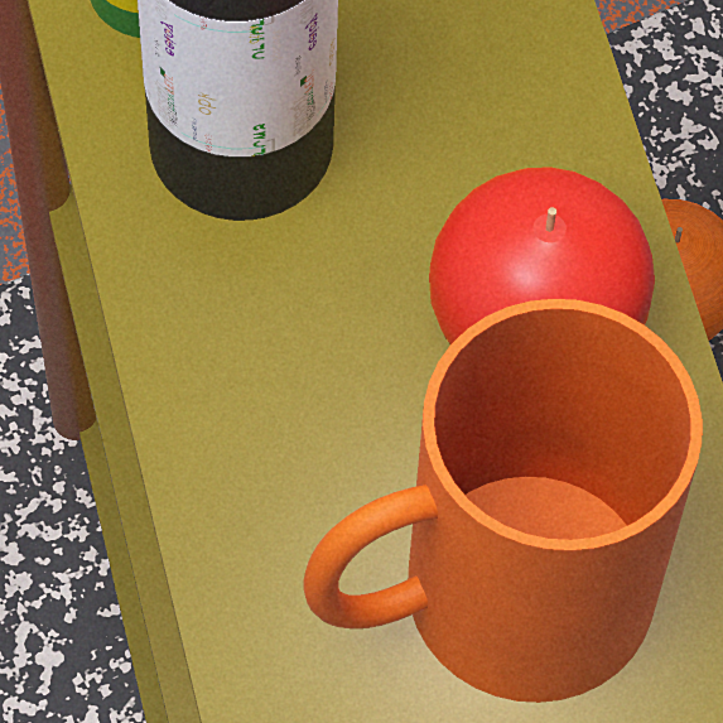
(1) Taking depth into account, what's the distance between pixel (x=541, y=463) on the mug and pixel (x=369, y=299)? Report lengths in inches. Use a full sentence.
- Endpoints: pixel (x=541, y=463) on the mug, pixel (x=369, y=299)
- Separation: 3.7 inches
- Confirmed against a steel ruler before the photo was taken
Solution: Going straight from pixel (x=541, y=463) on the mug to pixel (x=369, y=299) covers 3.7 inches.
